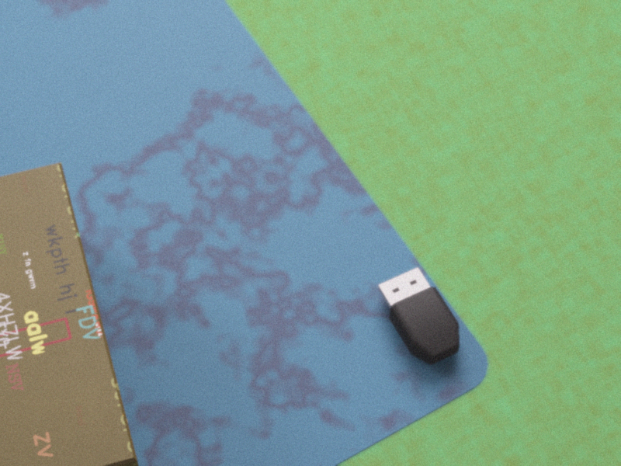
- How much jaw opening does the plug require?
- 1.7 cm
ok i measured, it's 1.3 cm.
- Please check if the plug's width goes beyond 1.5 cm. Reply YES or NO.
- NO
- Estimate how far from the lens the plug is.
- 35 cm
